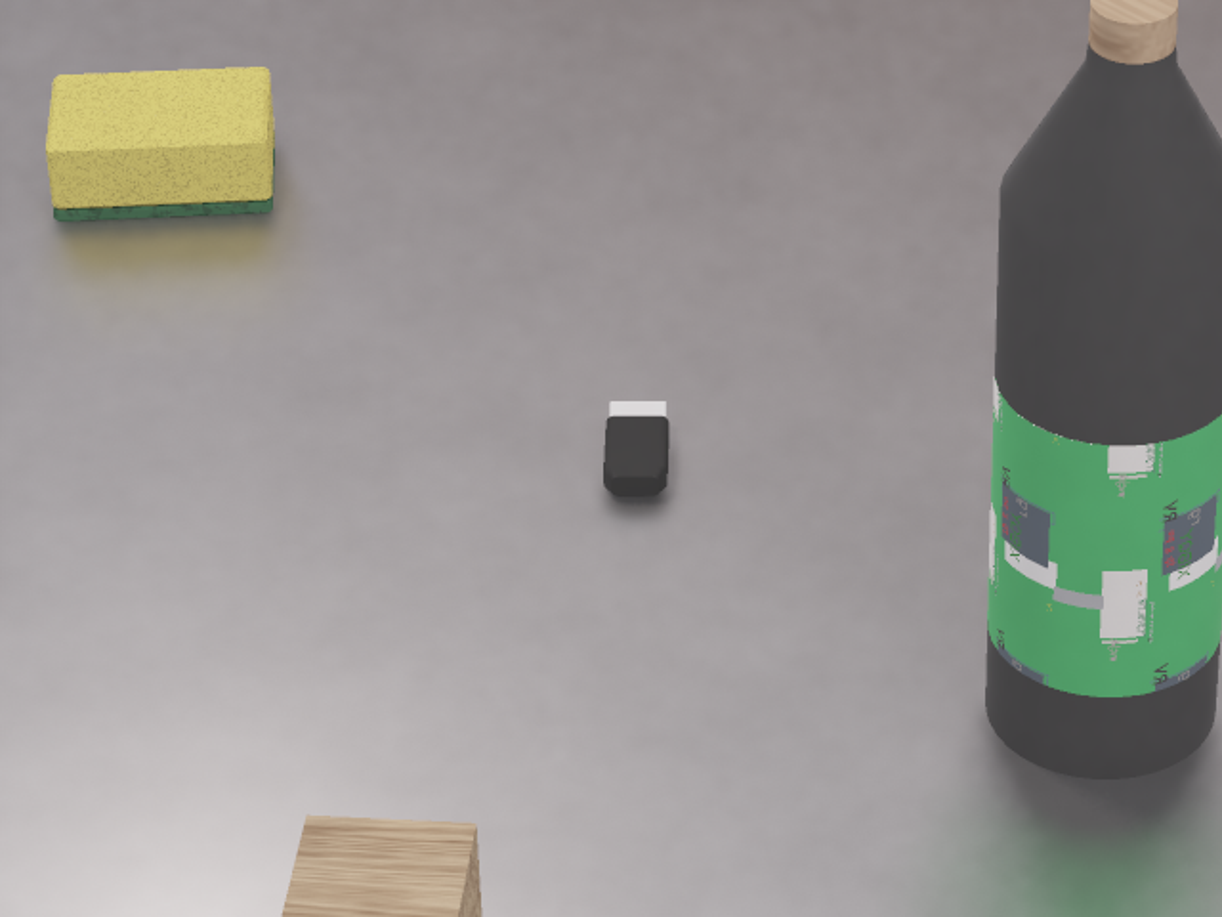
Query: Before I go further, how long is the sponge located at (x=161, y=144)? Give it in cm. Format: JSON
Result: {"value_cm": 10}
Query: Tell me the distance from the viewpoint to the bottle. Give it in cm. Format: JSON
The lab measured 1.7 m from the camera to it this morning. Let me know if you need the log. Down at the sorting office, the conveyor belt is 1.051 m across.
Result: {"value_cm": 170}
